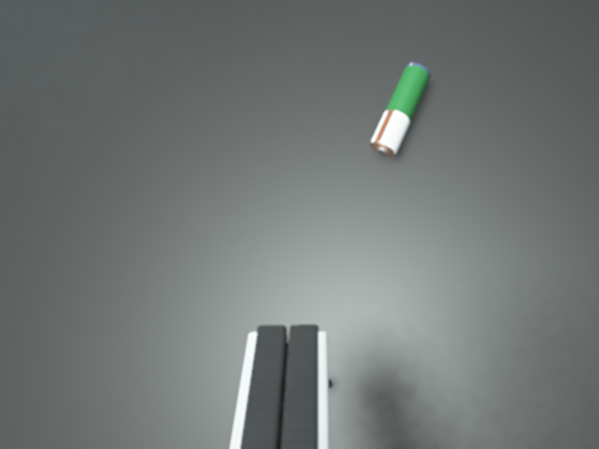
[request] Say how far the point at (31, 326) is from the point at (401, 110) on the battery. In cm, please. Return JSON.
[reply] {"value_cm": 23.3}
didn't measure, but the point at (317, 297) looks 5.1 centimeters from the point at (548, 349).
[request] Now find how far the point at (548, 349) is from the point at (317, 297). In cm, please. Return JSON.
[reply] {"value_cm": 10.7}
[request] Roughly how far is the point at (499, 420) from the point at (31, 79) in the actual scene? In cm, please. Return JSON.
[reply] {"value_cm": 35.5}
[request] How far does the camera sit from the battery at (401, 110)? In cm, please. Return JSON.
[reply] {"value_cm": 23.2}
